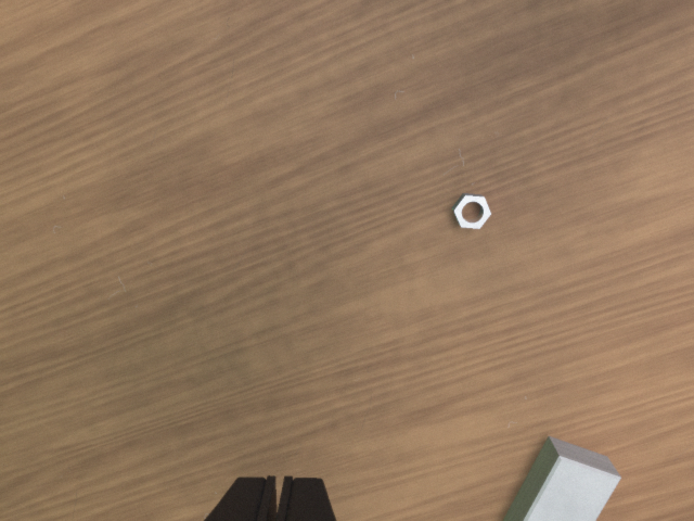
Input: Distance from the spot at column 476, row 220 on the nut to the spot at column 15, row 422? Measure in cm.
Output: About 29 cm
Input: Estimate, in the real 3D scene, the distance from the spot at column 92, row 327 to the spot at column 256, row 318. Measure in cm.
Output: About 9 cm
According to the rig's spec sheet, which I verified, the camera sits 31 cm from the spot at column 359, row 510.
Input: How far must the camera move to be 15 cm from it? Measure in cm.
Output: 16 cm
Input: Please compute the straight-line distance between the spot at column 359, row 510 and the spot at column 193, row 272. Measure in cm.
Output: About 16 cm
